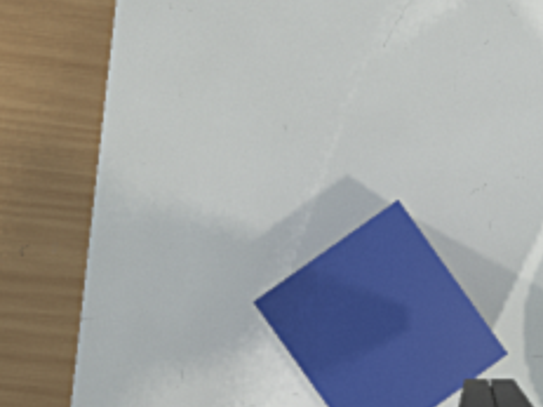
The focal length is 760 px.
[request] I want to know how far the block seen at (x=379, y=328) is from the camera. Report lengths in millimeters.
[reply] 234 millimetres
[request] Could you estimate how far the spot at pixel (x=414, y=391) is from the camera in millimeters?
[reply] 231 millimetres
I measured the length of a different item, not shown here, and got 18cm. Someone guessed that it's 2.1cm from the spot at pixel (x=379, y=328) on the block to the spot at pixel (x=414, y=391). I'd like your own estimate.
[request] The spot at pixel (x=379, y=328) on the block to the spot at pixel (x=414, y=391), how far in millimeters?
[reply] 23 millimetres
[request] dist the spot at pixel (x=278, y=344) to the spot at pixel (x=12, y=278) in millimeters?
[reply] 101 millimetres
